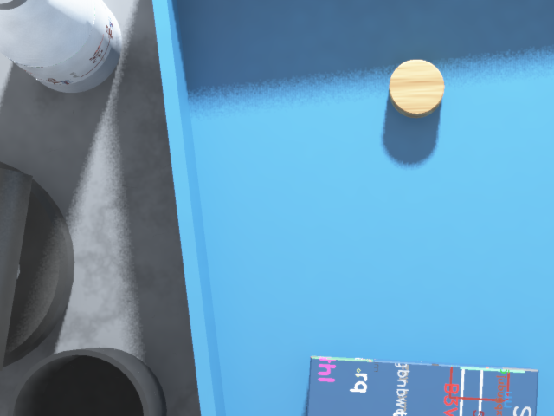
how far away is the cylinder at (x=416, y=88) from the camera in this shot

about 112.1cm

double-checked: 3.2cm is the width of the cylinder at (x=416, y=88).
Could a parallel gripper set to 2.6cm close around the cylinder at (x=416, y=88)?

no

